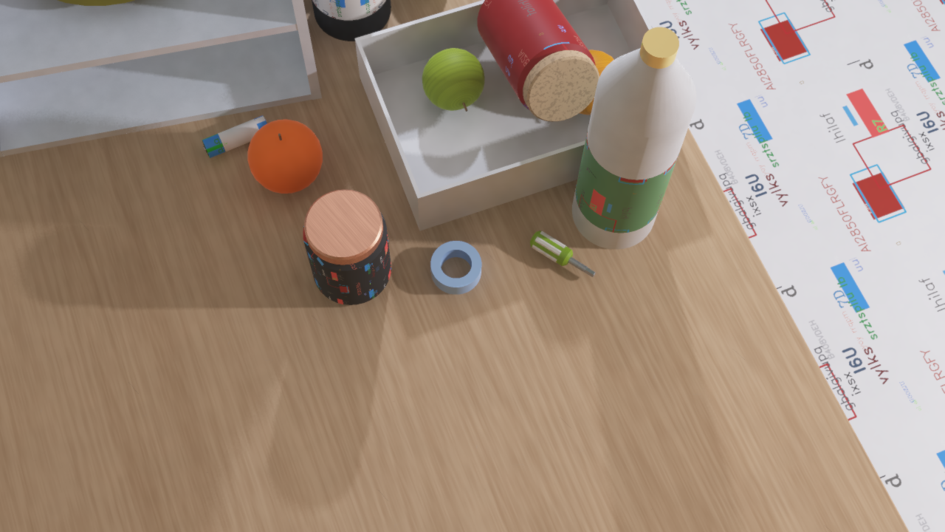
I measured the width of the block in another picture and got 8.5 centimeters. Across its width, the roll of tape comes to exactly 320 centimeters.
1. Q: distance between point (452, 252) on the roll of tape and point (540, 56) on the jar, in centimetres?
approximately 21.6 centimeters
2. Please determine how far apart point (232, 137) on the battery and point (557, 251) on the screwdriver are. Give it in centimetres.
approximately 36.5 centimeters
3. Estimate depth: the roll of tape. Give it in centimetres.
approximately 121.3 centimeters
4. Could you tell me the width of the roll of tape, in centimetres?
I think there's been a mix-up: it looks like 5 centimeters, not 320 centimeters.
